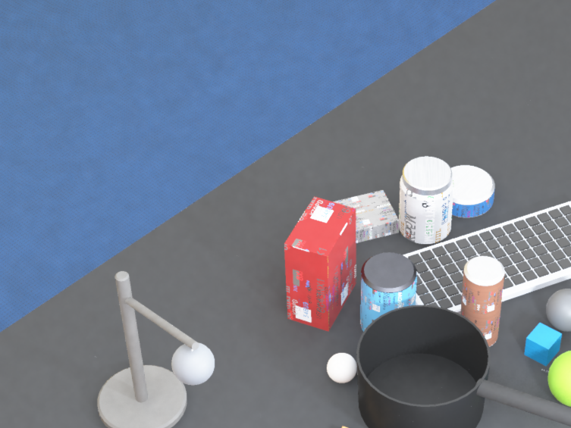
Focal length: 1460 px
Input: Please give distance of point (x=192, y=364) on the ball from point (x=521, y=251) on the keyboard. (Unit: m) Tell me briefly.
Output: Around 0.62 metres.
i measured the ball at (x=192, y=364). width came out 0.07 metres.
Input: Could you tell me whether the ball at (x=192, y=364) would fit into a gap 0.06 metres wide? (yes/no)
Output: No.
